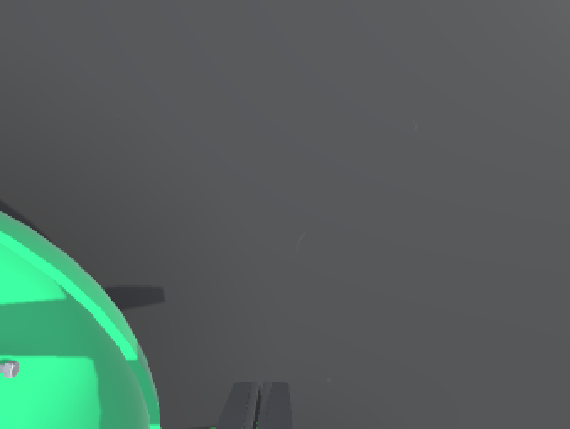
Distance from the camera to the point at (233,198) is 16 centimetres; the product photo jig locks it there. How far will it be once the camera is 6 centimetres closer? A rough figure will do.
10 centimetres.

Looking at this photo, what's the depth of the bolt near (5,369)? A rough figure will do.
Roughly 19 centimetres.

